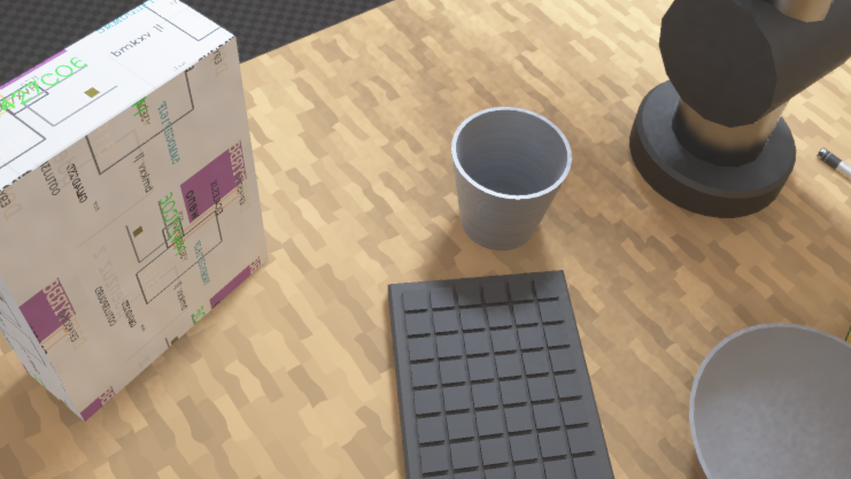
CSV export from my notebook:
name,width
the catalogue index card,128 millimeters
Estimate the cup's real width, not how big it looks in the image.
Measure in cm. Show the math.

Depth ≈ 62.5 cm
Edges: (455, 184), (568, 170)
Size in the image = √((568 - 455)² + (184 - 170)²) = 114 px
Focal length ≈ 870 px
True size = depth × size in the image / focal length = 62.5 × 114 / 870 = 8.2 cm
